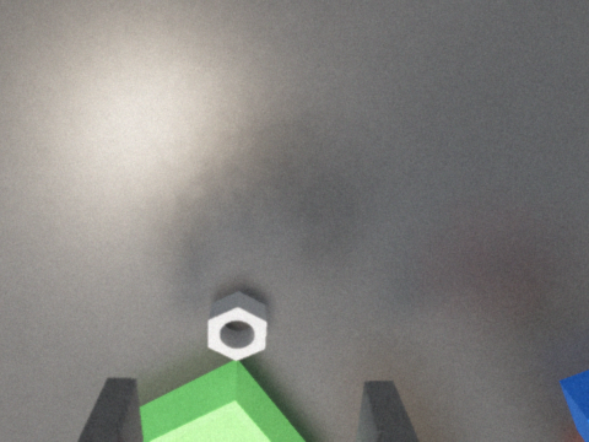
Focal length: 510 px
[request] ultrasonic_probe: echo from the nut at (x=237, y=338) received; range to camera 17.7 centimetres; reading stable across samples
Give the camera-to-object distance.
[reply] 17.7 centimetres
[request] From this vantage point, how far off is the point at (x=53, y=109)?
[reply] 14.3 centimetres
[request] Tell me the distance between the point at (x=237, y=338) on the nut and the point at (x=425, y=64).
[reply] 10.5 centimetres
